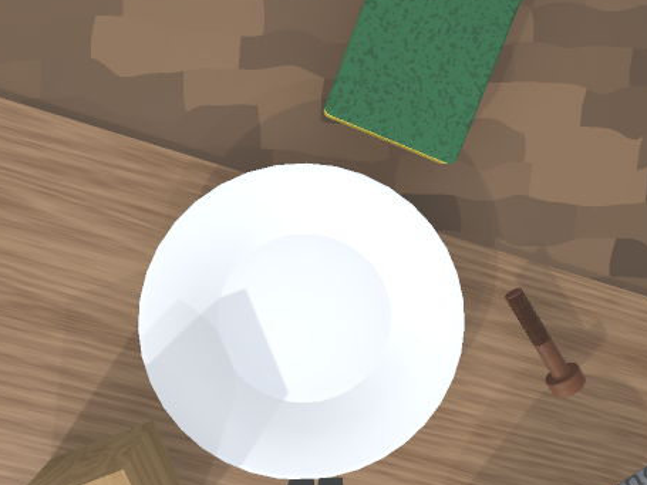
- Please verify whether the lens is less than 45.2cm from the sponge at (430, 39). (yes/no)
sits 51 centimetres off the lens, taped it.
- No
